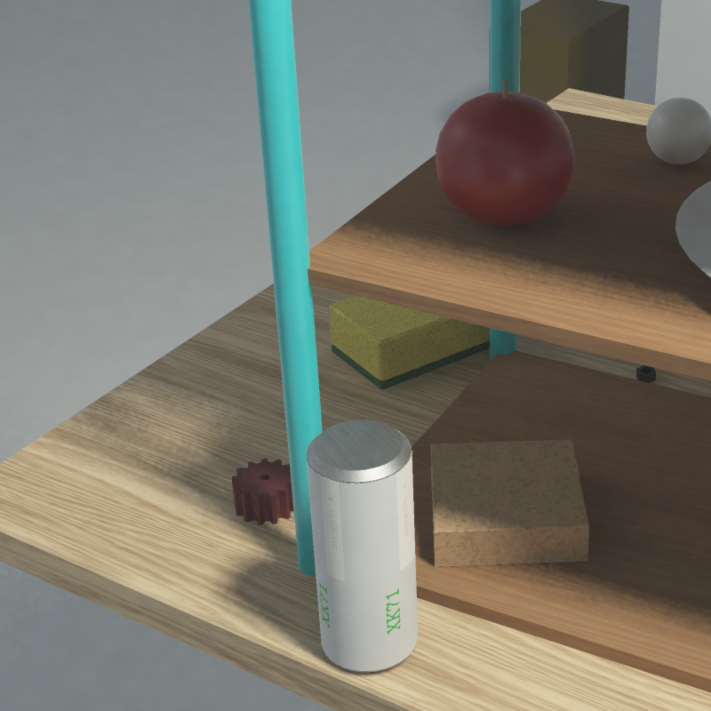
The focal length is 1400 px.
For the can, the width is 2in.
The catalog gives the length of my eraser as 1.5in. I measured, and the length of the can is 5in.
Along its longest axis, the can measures 5in.
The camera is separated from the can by 25in.
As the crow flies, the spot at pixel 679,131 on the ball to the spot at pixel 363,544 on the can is 11in.
